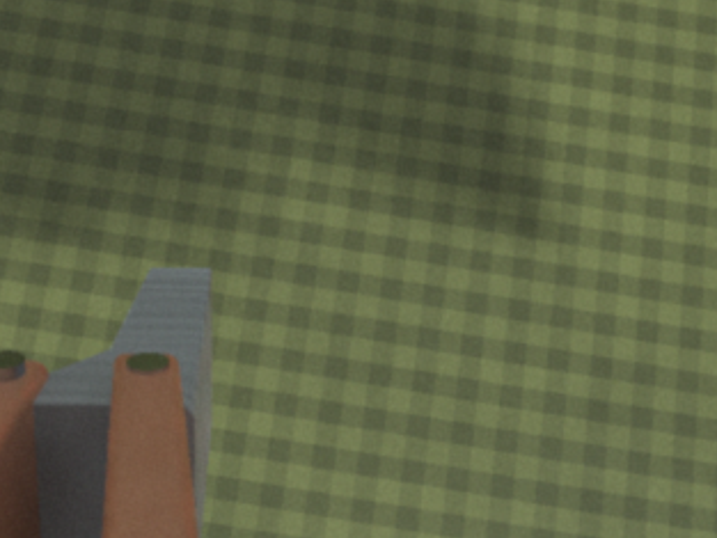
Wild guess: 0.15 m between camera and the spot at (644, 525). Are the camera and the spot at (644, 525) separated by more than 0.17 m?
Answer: yes
